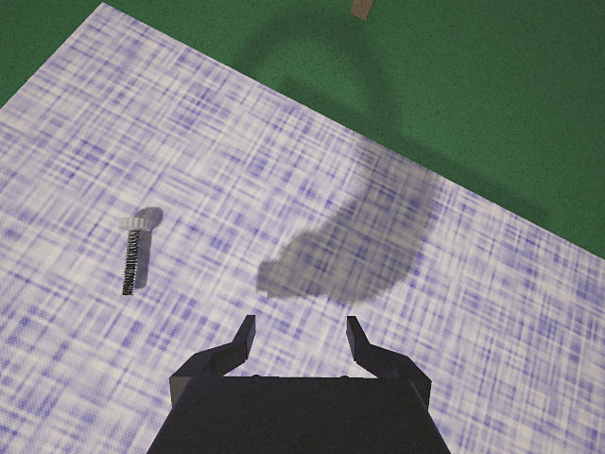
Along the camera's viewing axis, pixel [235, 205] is 199 mm out.
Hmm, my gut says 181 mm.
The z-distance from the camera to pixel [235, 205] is 199 mm.
